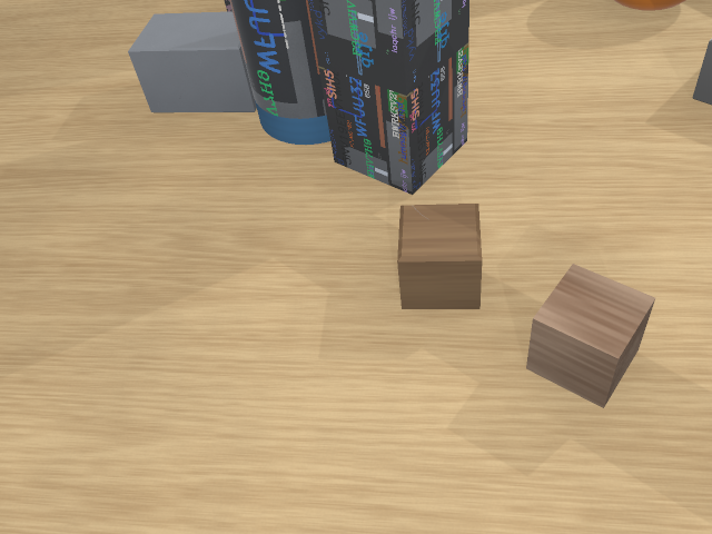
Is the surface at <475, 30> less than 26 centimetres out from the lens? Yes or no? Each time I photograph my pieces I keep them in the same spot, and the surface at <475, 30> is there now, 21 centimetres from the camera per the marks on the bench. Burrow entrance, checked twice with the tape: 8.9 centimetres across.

yes

